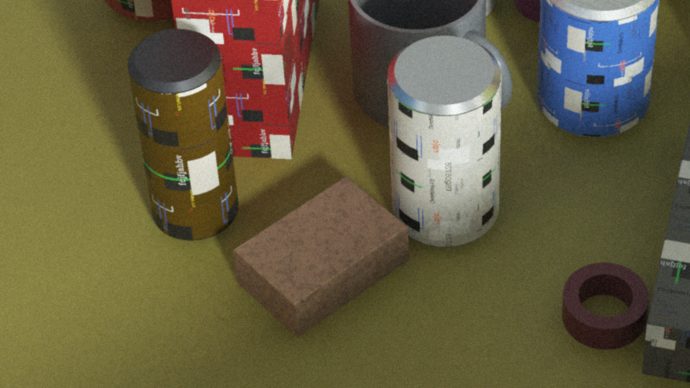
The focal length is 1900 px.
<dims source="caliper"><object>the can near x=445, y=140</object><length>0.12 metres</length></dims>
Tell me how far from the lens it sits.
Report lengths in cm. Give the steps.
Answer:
Physical span = 12.0 cm, as given
Opposite edges: (444, 35), (444, 247)
Span in the image = 247 - 35 = 212 px
Distance from the camera = focal length * physical span / span in the image = 1900 * 12.0 / 212 = 107.5 cm
